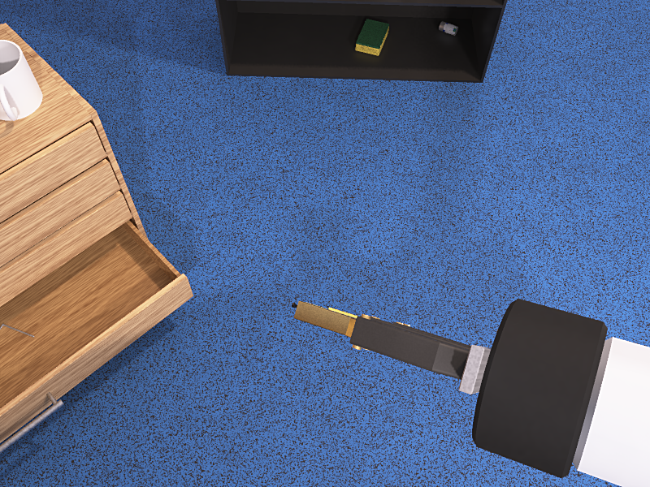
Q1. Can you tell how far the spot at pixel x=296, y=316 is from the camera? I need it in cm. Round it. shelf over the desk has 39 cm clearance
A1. 34 cm

